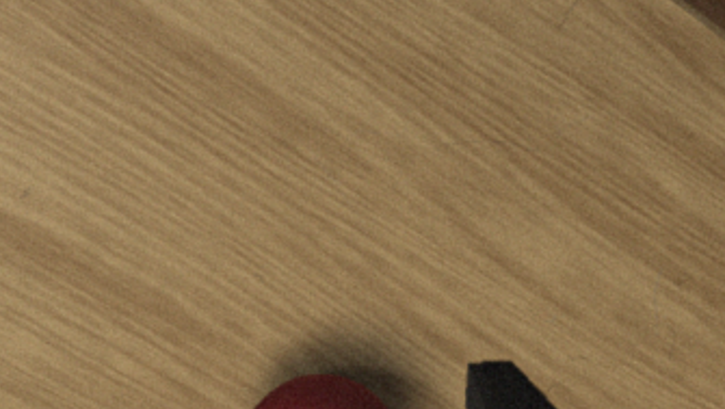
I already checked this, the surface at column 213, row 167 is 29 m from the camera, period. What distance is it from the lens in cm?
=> That 29 m doesn't fit this picture. I'd estimate 29 cm.
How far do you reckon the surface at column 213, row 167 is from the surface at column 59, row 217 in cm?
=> 4 cm
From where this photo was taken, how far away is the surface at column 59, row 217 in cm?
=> Close to 28 cm.
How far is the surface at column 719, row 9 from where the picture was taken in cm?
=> Maybe 108 cm.
